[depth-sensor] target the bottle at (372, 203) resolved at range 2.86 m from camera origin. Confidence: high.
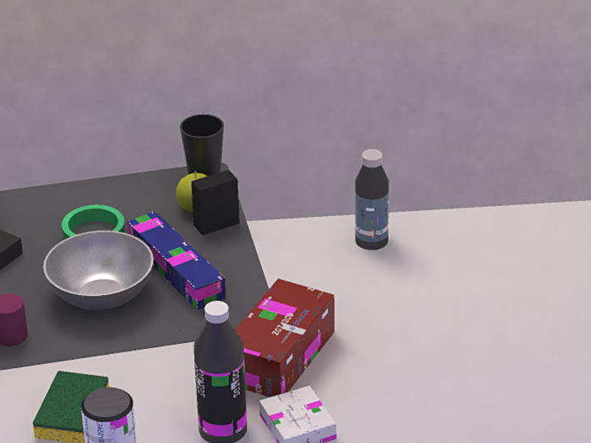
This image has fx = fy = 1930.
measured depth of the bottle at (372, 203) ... 2.86 m
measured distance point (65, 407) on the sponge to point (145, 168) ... 0.82 m
